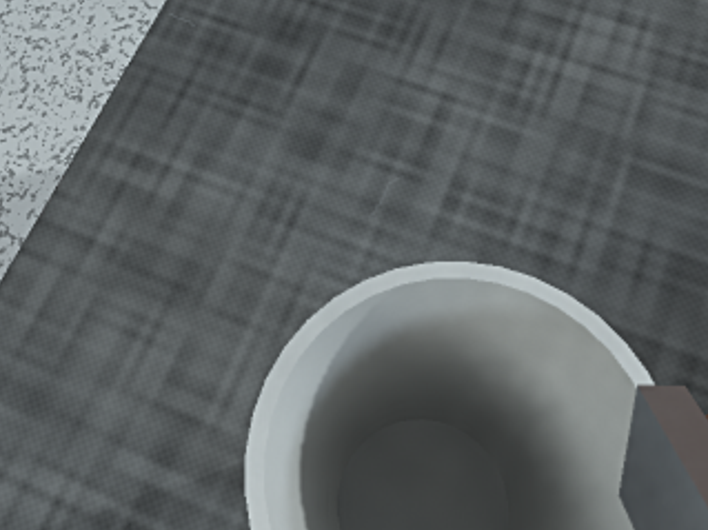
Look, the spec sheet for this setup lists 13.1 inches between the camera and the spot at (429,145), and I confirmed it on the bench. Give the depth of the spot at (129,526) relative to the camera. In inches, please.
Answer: The spot at (129,526) sits 11.3 inches from the camera.
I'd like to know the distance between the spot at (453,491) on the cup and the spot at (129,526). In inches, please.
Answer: Taking depth into account, the spot at (453,491) on the cup and the spot at (129,526) are 4.2 inches apart.
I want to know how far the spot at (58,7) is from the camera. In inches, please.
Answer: The z-distance from the camera to the spot at (58,7) is 67.9 inches.
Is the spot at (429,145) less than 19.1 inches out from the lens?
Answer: Yes
